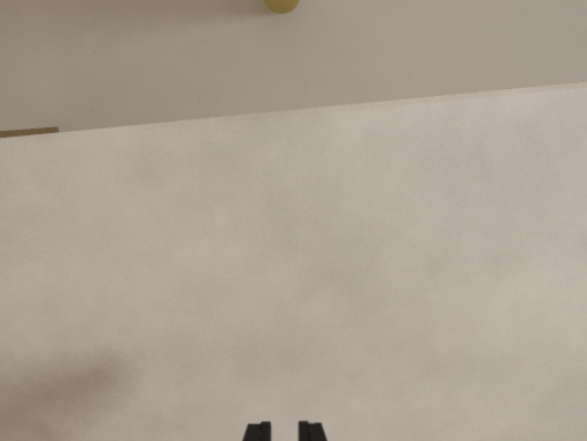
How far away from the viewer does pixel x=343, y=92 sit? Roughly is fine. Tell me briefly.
I'd estimate 102 cm.

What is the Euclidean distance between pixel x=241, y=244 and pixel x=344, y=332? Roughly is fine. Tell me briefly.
Roughly 6 cm in a straight line.

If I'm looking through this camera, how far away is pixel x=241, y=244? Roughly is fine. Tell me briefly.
It's roughly 16 cm from the lens.

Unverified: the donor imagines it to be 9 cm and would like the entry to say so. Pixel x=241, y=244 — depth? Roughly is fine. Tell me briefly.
16 cm or so.

